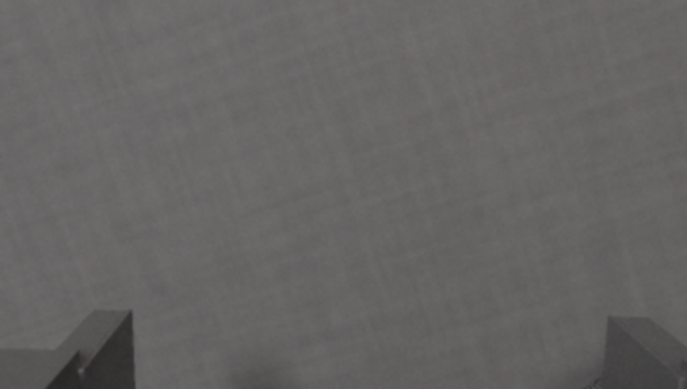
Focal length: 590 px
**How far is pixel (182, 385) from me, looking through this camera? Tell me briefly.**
Looks like 184 mm.

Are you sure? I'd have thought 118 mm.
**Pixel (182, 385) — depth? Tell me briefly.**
184 mm from the camera.

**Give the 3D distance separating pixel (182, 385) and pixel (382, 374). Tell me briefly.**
62 mm or so.

